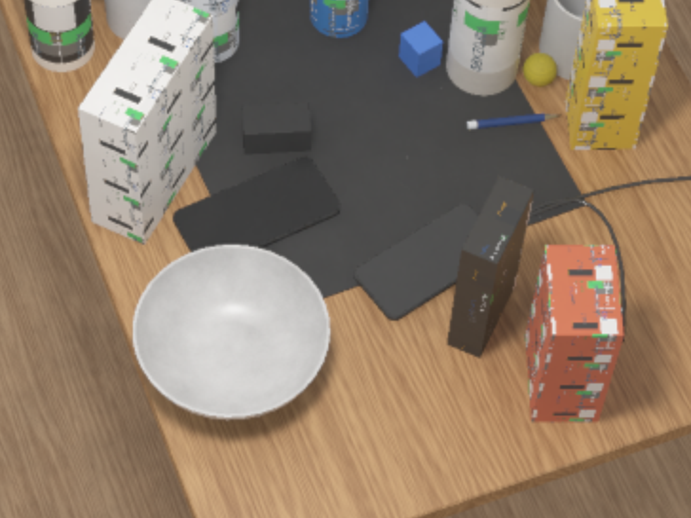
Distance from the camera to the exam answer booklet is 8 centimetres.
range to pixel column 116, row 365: 294 centimetres
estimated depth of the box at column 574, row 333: 195 centimetres
